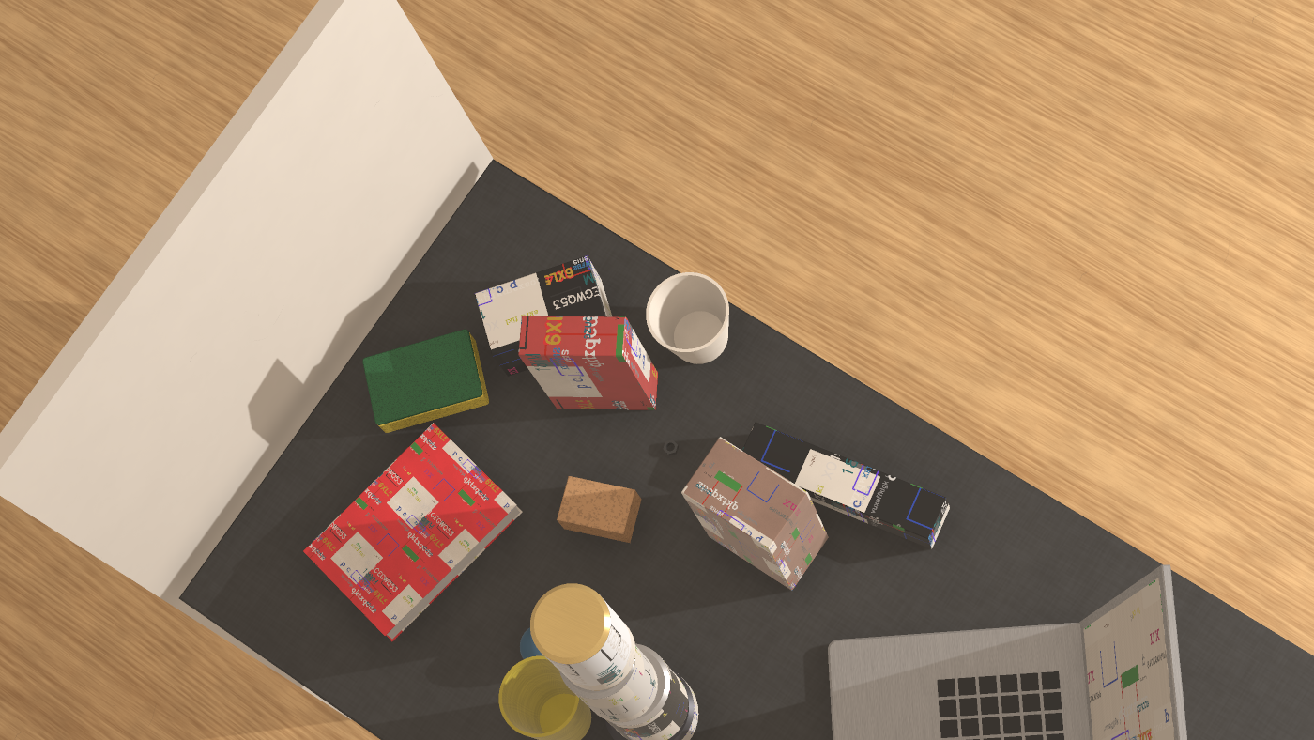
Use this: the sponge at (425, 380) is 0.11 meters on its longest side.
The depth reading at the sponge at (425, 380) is 2.55 meters.
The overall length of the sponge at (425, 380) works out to 0.11 meters.
